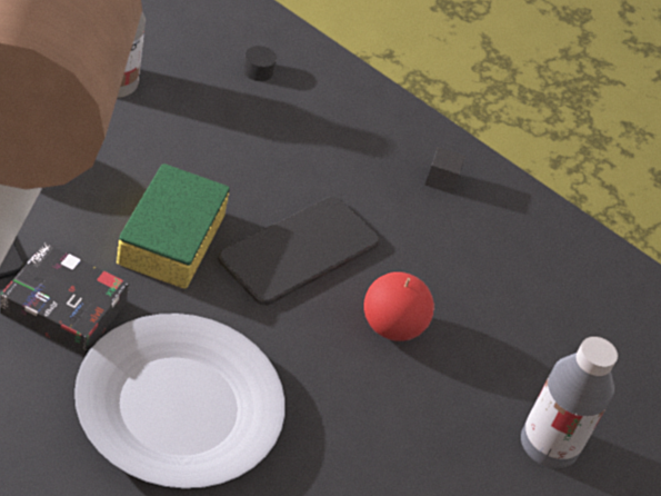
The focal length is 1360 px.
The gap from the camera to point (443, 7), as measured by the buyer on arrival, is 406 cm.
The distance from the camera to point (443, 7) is 406 cm.
